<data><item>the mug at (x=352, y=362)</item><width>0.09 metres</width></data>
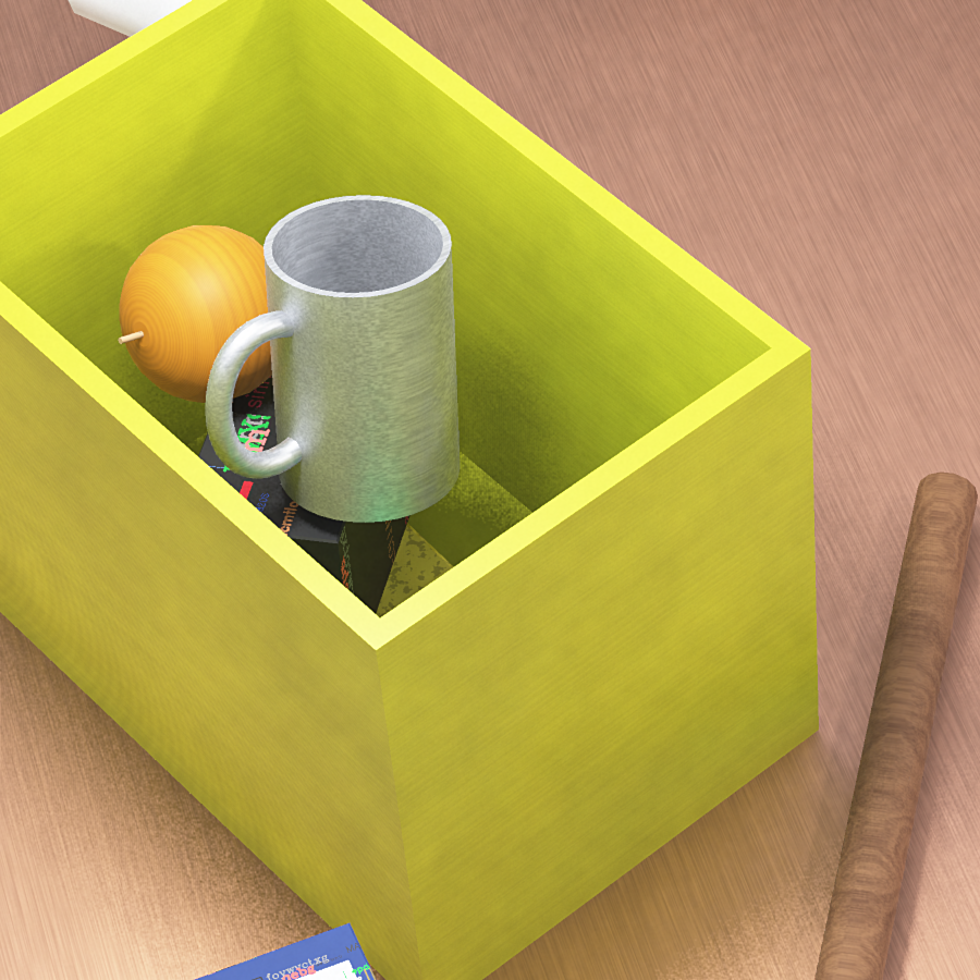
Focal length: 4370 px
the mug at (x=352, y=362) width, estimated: 0.09 metres.
